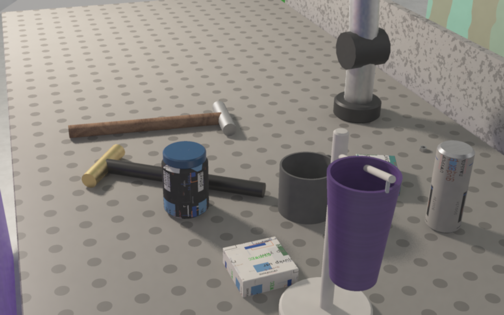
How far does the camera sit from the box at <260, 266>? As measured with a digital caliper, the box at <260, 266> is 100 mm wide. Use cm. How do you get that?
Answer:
Physical span ≈ 10.0 cm (your figure)
Edge pixels: (229, 273), (290, 258)
Span in the image = √((290 - 229)² + (273 - 258)²) = 63 px
Focal length ≈ 660 px
Depth = focal length · physical span / span in the image = 660 · 10.0 / 63 = 104.8 cm
